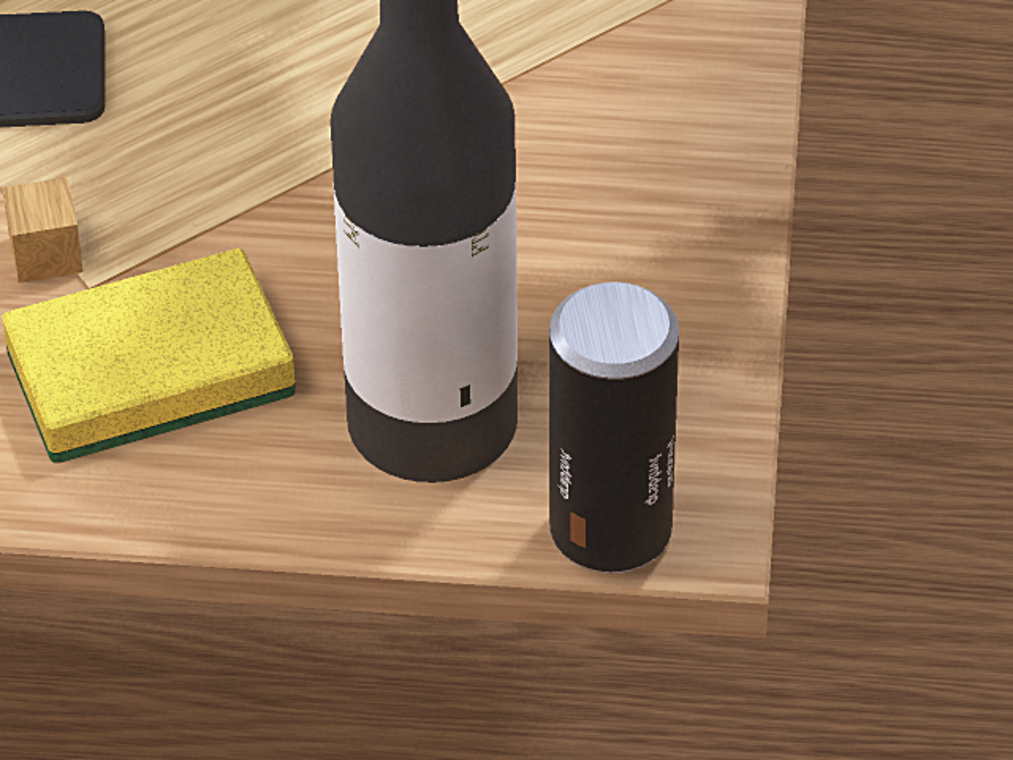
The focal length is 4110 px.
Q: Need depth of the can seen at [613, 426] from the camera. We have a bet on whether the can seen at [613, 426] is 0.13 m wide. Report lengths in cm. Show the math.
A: Physical size ≈ 5.2 cm
Edge pixels: (550, 427), (675, 427)
Apparent size = 675 − 550 = 125 px
Depth = focal length × physical size / apparent size = 4110 × 5.2 / 125 = 171.0 cm
